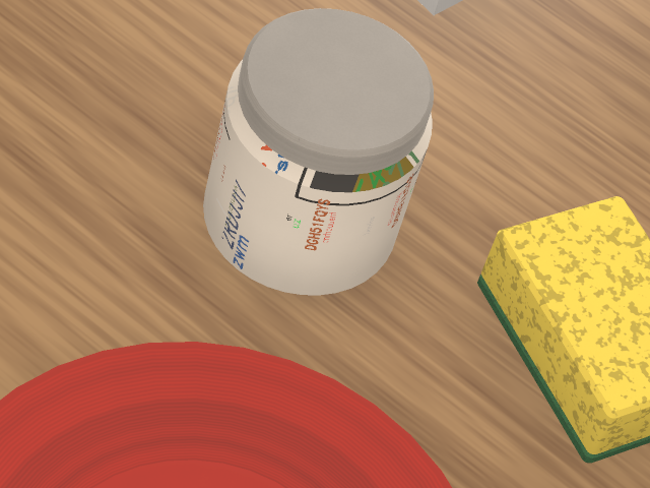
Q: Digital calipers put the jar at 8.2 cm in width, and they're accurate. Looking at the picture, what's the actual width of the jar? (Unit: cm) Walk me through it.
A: True size ≈ 8.2 cm (as stated)
Answer: 8.2 cm
